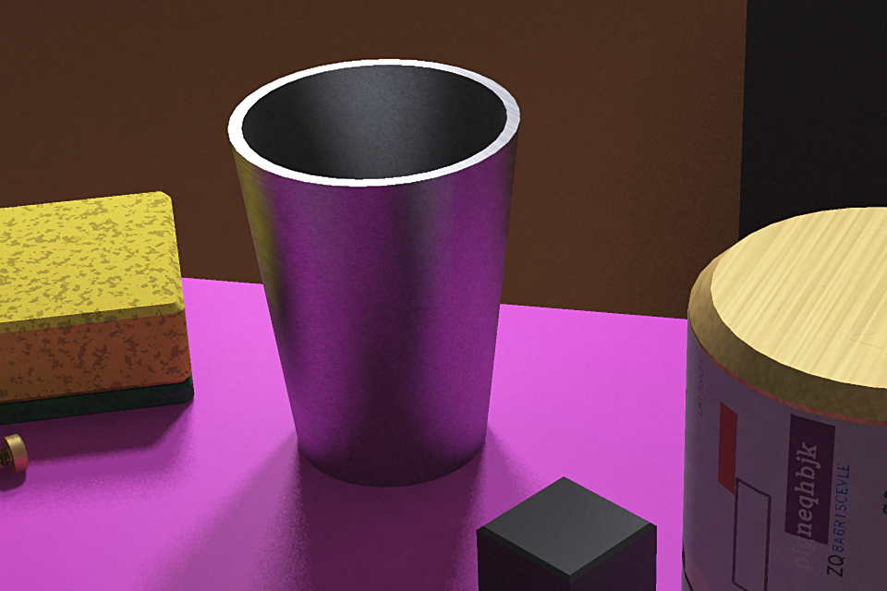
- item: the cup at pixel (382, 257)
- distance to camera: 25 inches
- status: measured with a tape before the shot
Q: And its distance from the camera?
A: 25 inches.
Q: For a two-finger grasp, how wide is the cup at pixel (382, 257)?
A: 3 inches
